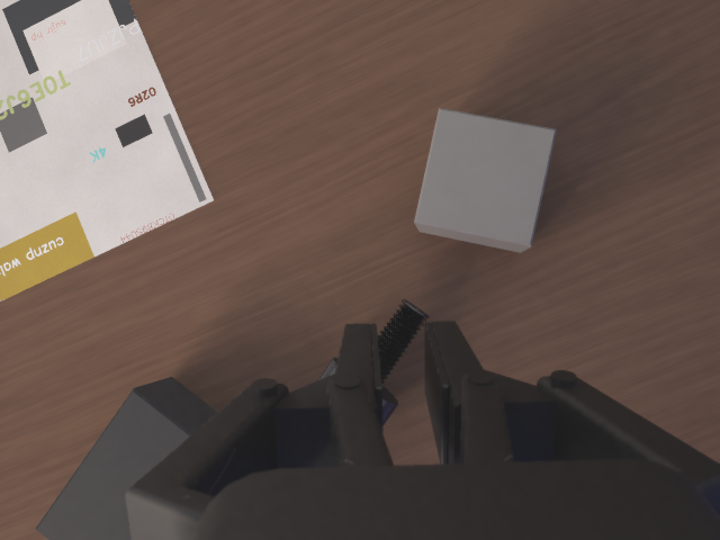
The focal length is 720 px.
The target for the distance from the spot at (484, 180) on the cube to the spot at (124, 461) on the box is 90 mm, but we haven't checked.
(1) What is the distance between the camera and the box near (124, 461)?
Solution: 246 mm
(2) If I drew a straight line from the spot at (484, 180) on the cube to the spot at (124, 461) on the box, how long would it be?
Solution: 155 mm
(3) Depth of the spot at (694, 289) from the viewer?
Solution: 258 mm
